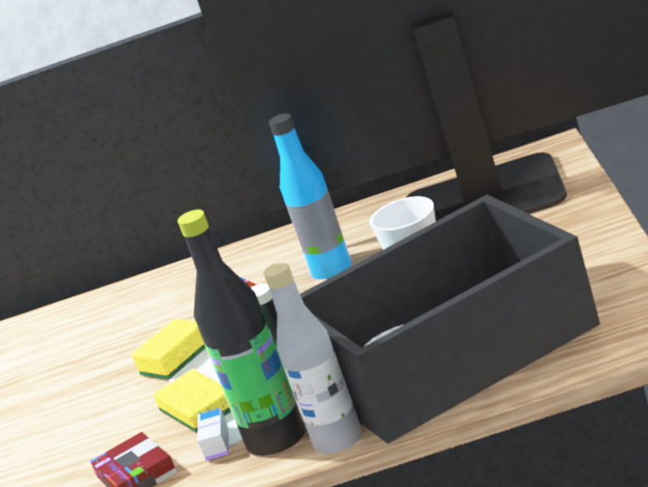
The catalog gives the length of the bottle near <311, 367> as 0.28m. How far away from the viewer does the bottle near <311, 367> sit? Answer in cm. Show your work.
Physical span ≈ 28.0 cm, as given
Endpoints: (273, 263), (342, 450)
Span in pixels = √((342 − 273)² + (450 − 263)²) = 199 px
Focal length ≈ 1700 px
Depth = focal length × physical span / span in pixels = 1700 × 28.0 / 199 = 239.2 cm
